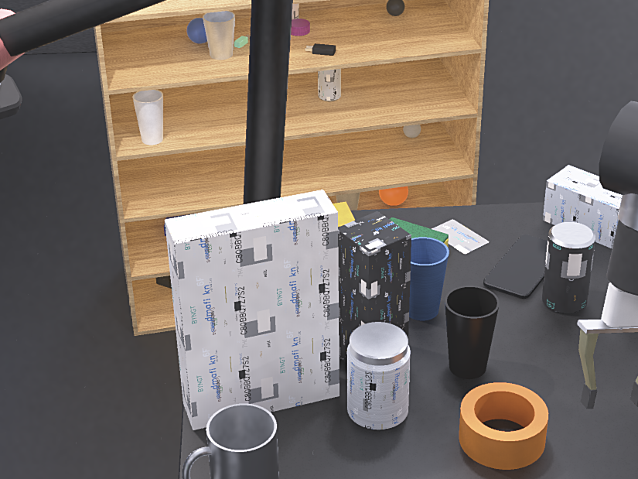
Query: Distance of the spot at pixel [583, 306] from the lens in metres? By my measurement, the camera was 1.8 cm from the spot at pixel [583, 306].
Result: That 1.8 cm doesn't fit this picture. I'd estimate 1.79 metres.
